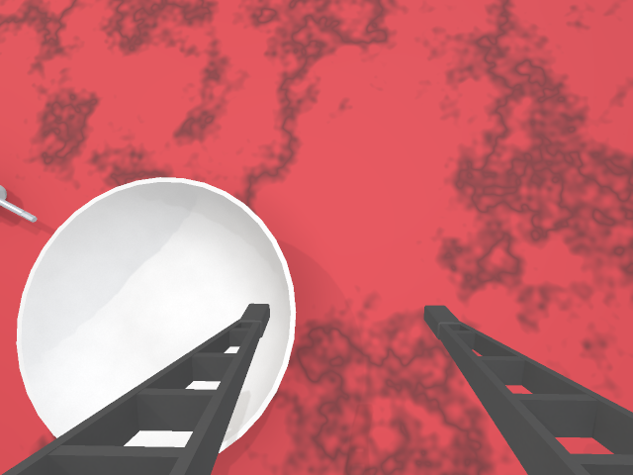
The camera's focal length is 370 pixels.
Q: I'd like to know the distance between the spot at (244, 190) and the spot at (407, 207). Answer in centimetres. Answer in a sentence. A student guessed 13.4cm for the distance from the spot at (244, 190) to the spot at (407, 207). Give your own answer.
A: Measured point to point, the spot at (244, 190) and the spot at (407, 207) are 11.5 centimeters apart.
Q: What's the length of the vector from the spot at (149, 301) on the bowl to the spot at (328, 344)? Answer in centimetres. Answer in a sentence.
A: The distance from the spot at (149, 301) on the bowl to the spot at (328, 344) is 12.5 centimeters.
